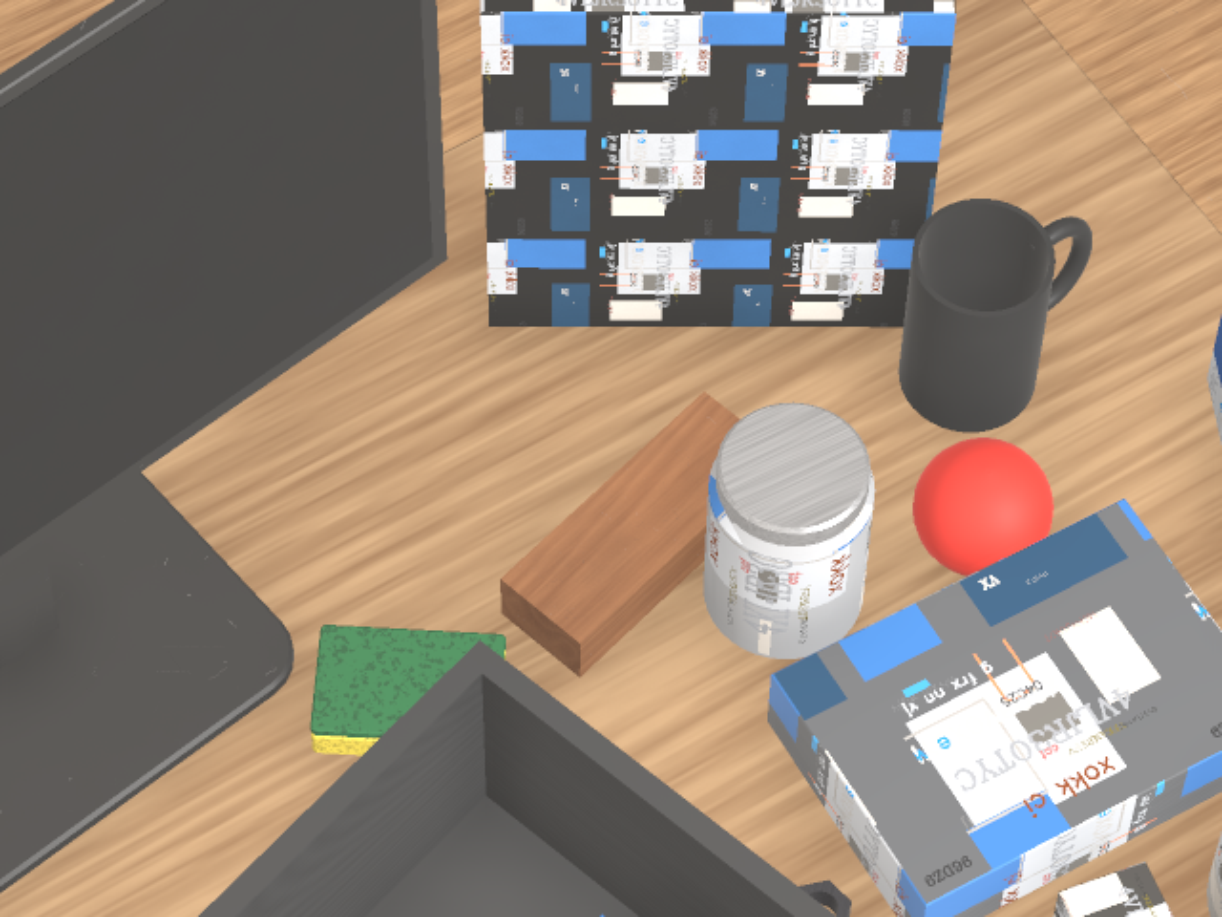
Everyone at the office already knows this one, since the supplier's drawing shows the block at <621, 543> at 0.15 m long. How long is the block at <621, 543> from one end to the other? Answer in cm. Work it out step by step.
Physical size ≈ 15.0 cm (from the question)
No estimate is needed, so the answer is 15.0 cm.
